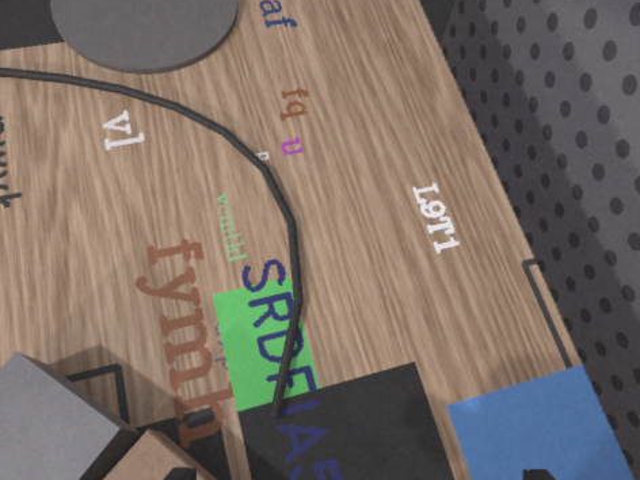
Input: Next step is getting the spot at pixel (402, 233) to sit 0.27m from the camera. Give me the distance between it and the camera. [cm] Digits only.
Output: 24.5
